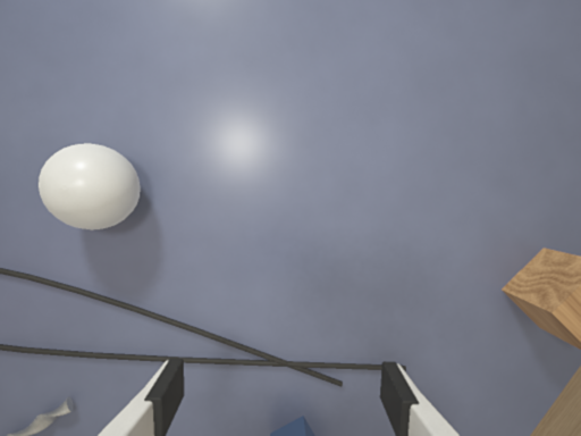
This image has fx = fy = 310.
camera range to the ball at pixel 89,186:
185mm
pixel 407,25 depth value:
236mm
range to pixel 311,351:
258mm
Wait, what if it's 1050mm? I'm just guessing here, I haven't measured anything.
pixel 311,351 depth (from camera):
258mm
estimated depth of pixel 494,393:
269mm
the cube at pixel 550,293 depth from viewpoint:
223mm
